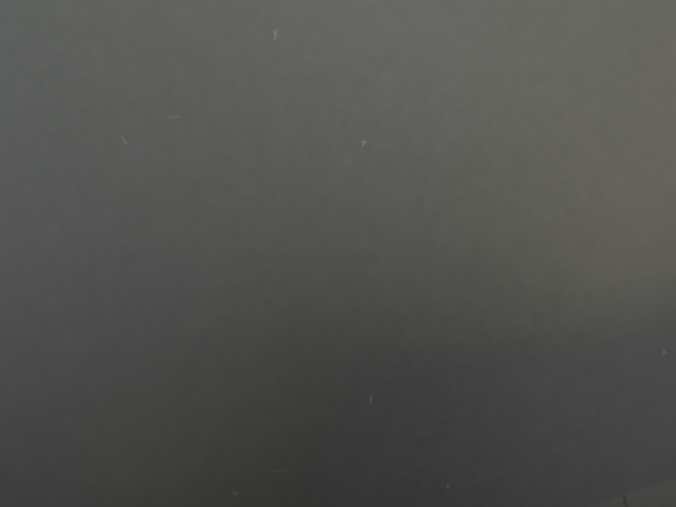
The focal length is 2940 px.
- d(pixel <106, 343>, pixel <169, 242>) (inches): 0.9
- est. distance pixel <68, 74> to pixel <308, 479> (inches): 4.1
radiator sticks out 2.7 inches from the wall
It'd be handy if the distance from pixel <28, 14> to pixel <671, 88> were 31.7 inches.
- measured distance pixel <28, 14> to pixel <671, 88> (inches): 4.5
